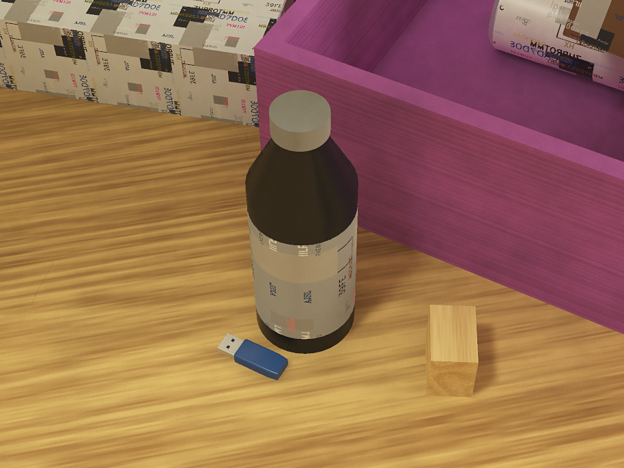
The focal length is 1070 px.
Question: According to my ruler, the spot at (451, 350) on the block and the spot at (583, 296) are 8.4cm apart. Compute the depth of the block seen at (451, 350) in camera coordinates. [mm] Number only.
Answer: 505

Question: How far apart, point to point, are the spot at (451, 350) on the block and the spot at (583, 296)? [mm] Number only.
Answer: 84

